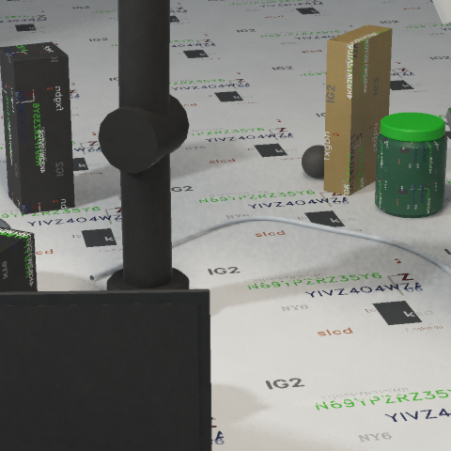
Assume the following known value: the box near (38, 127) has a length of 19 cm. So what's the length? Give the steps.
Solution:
Physical size ≈ 19.0 cm (your figure)
So the length is 19.0 cm.
